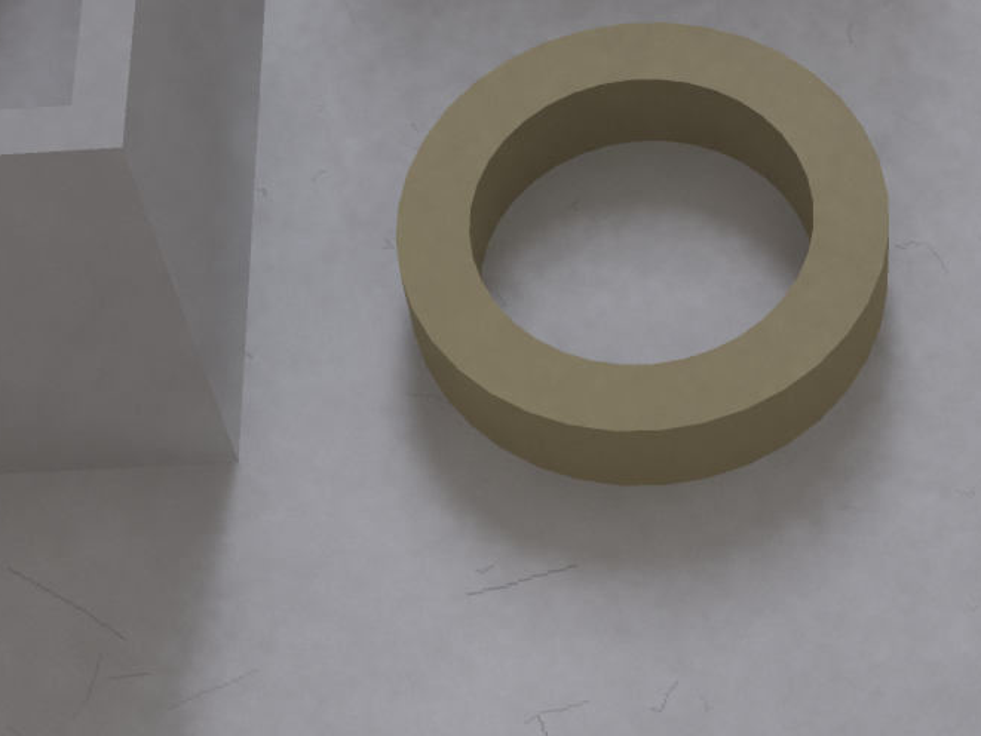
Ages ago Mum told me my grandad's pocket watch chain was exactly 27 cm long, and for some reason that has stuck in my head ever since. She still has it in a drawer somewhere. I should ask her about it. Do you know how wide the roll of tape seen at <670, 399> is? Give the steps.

Depth ≈ 60.4 cm
Edges: (398, 253), (888, 253)
Size in the image = 888 − 398 = 490 px
Focal length ≈ 2760 px
Actual size = depth × size in the image ÷ focal length = 60.4 × 490 ÷ 2760 = 10.7 cm
